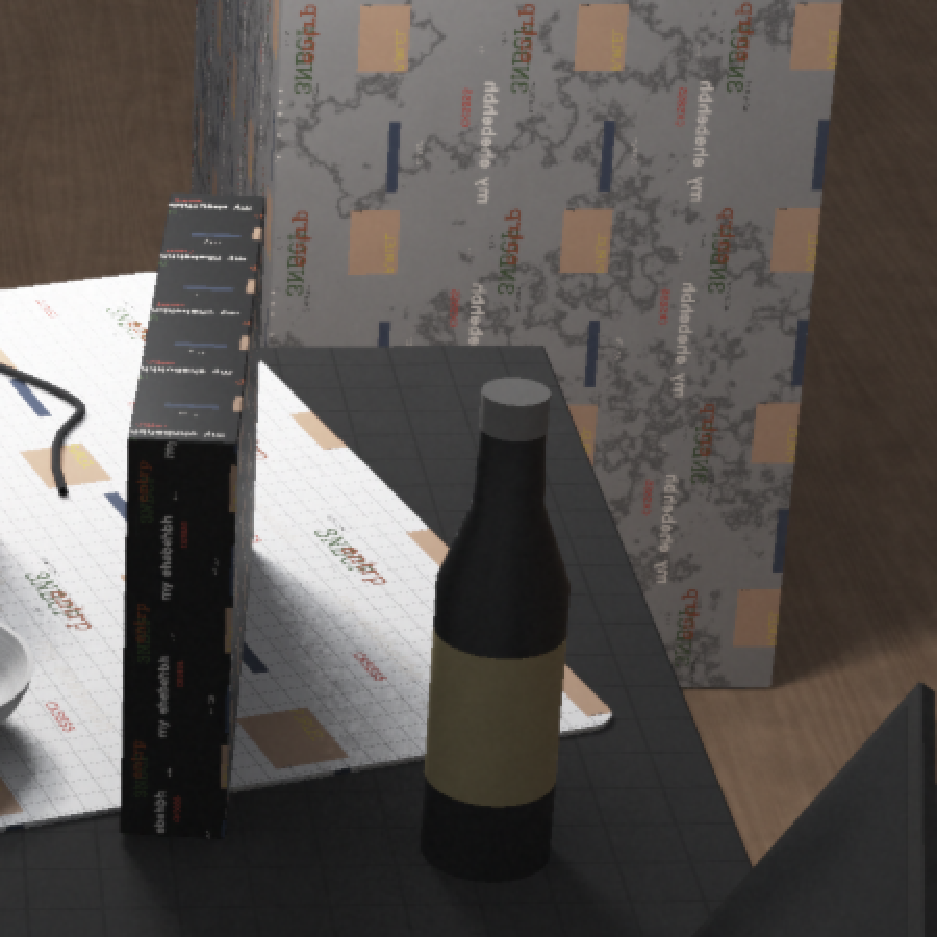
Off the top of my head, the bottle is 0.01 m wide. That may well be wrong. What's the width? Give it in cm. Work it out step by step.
Depth ~ 164.6 cm
Edges: (435, 626), (565, 635)
Apparent span = sqrt((565 - 435)**2 + (635 - 626)**2) = 130 px
Focal length ~ 3700 px
Physical span = depth * apparent span / focal length = 164.6 * 130 / 3700 = 5.8 cm
